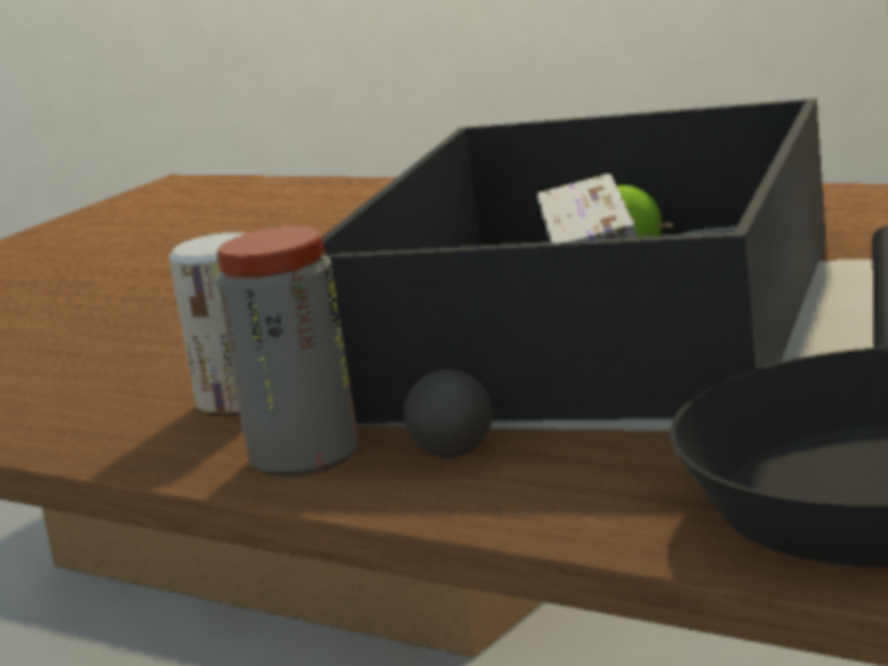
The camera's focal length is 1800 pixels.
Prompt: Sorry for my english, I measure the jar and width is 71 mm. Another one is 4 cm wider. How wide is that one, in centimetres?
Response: 11.1 cm

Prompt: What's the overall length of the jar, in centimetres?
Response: 15.8 cm

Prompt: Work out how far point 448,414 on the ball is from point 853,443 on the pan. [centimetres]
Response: 24.2 cm

